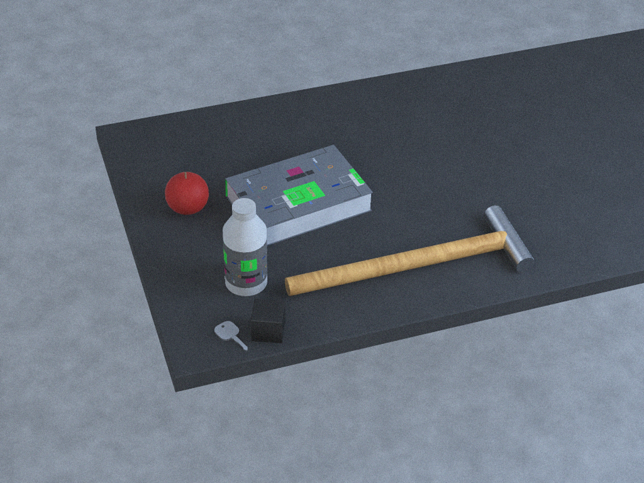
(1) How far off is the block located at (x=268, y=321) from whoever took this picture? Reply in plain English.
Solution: The camera is separated from the block located at (x=268, y=321) by 157 cm.
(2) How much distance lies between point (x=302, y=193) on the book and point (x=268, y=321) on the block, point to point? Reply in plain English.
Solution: Measured in 3D, the distance from point (x=302, y=193) on the book to point (x=268, y=321) on the block is 25 cm.
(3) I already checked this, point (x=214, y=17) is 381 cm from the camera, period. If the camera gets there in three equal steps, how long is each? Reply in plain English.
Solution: That comes to 127 cm.
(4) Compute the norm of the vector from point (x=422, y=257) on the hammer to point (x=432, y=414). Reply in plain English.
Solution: Measured in 3D, the distance from point (x=422, y=257) on the hammer to point (x=432, y=414) is 101 cm.
